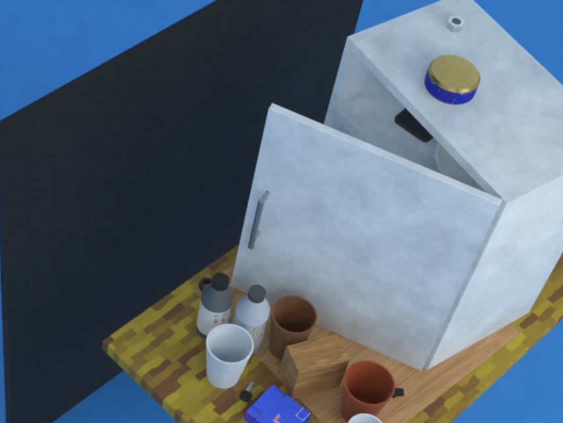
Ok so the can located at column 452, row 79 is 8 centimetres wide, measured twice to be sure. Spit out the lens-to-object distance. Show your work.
Physical size ~ 8.0 cm (given)
Edge pixels: (426, 71), (477, 88)
Size in pixels = sqrt((477 - 426)**2 + (88 - 71)**2) = 54 px
Focal length ~ 1220 px
Distance = focal length * physical size / size in pixels = 1220 * 8.0 / 54 = 180.7 cm
